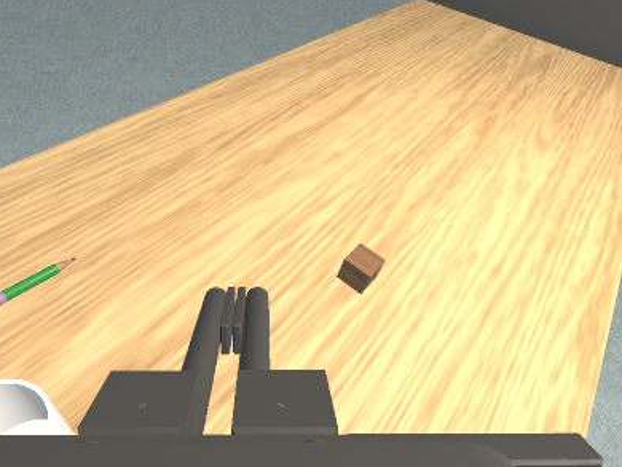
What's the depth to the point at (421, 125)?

Roughly 79.1 cm from the viewpoint.

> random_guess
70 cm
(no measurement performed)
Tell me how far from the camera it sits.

Roughly 79.1 cm.

